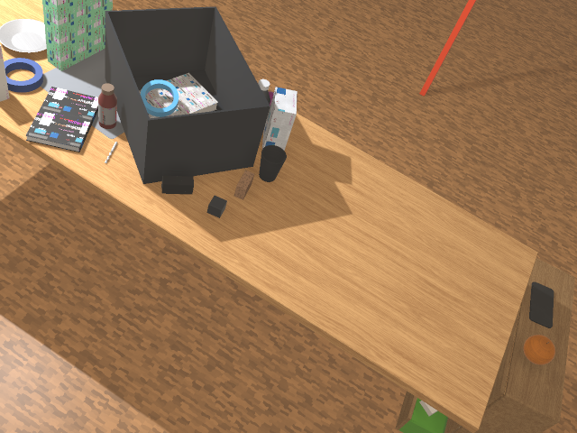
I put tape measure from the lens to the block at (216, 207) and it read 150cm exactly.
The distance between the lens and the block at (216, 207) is 150cm.
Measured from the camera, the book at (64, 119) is 158cm away.
